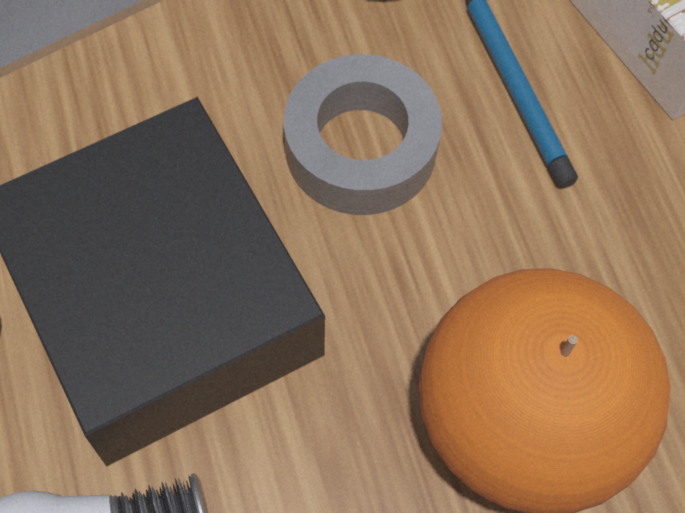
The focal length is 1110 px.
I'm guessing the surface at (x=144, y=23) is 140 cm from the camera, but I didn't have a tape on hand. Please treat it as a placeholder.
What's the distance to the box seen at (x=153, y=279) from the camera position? It's 34 cm away.
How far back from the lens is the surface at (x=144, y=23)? 42.5 cm from the camera.
